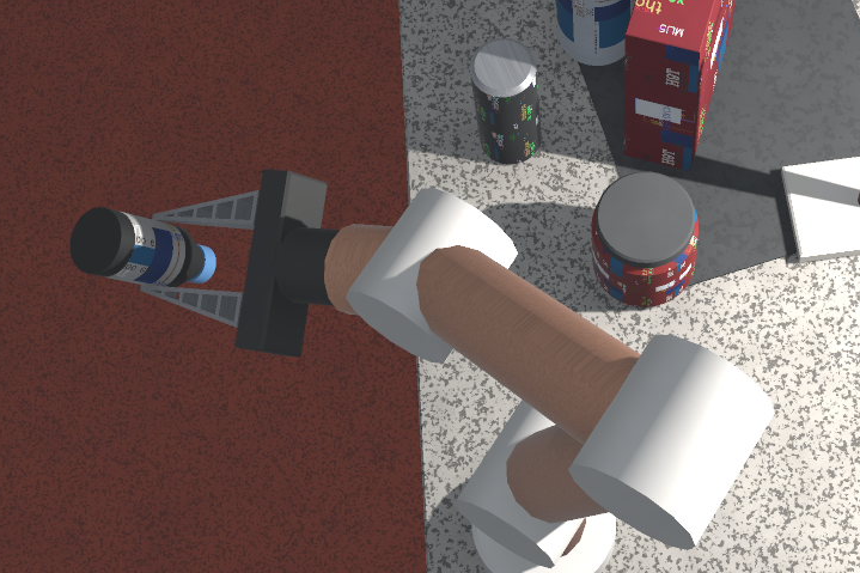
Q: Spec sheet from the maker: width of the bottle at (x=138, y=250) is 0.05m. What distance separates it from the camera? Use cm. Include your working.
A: Physical span ≈ 5.0 cm (given)
Opposite edges: (135, 282), (151, 218)
Span in the image = √((151 − 135)² + (282 − 218)²) = 66 px
Focal length ≈ 1940 px
Depth = focal length × physical span ÷ span in the image = 1940 × 5.0 ÷ 66 = 147.0 cm
